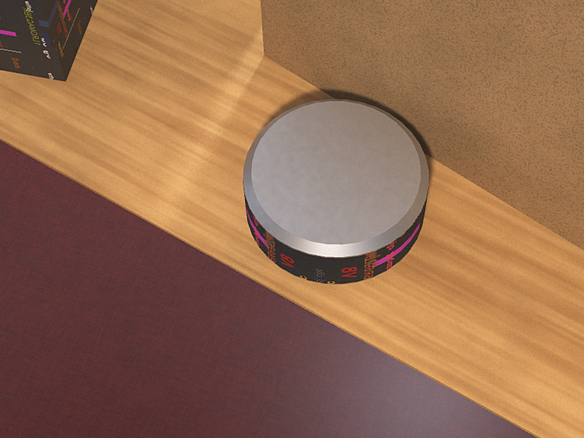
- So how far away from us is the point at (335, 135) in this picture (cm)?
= 55.6
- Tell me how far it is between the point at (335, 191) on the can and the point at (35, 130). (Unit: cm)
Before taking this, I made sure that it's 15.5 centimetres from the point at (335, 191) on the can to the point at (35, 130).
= 15.5
